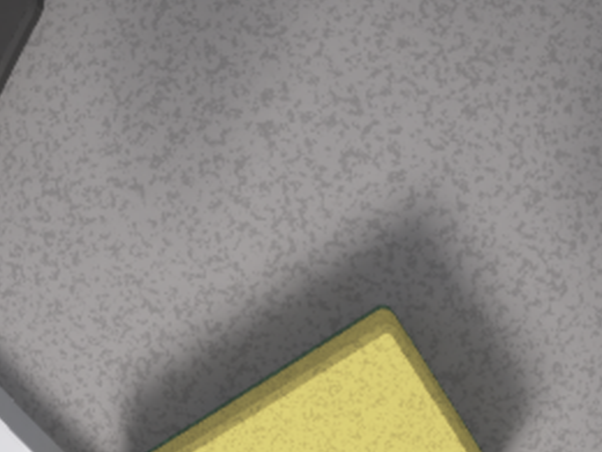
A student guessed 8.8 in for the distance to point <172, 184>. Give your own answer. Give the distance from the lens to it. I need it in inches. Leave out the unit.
7.7

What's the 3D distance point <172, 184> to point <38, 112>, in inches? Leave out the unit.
2

